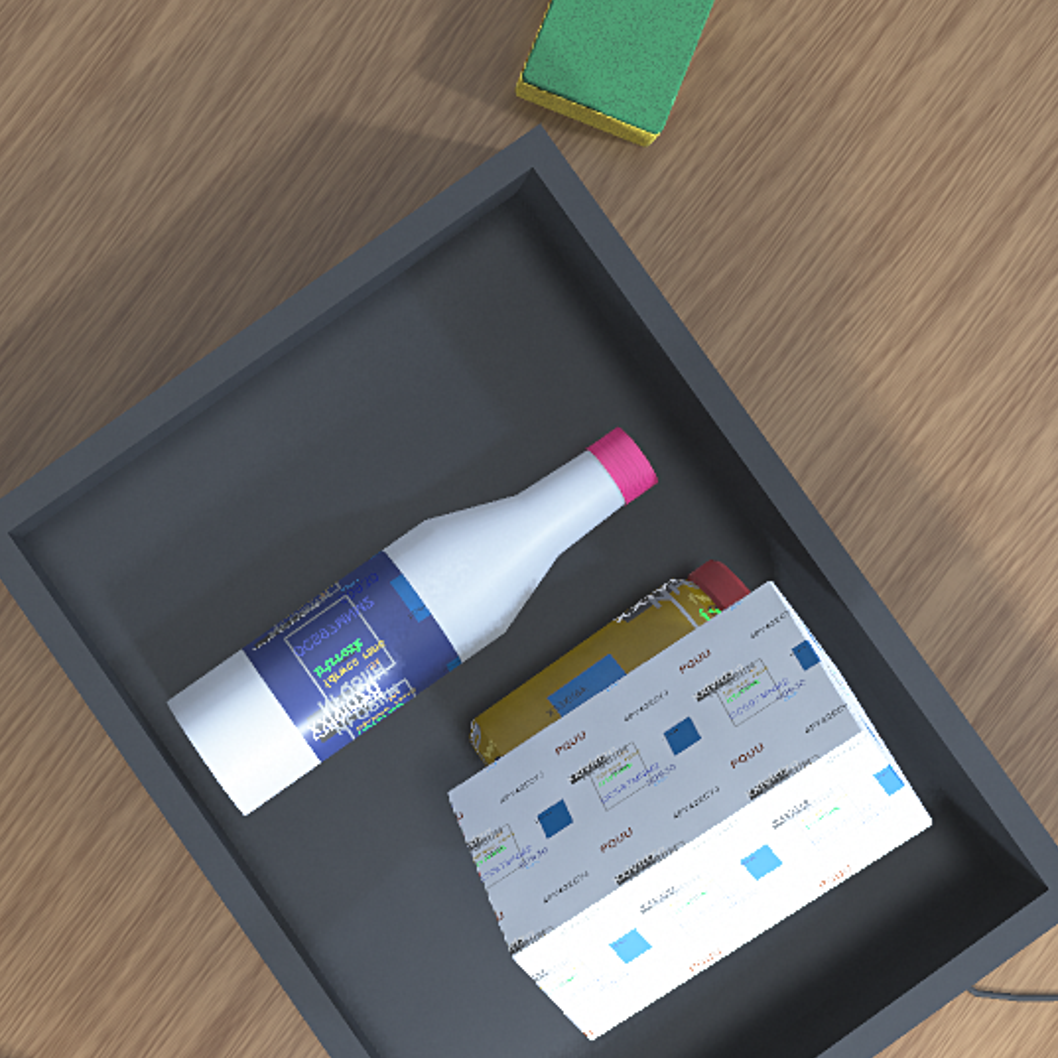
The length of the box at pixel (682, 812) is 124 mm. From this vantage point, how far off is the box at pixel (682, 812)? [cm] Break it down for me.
Physical size ≈ 12.4 cm (given)
Edge pixels: (499, 925), (853, 700)
Size in the image = sqrt((853 - 499)^2 + (925 - 700)^2) = 419 px
Focal length ≈ 2730 px
Distance from the camera = focal length * physical size / size in the image = 2730 * 12.4 / 419 = 80.8 cm
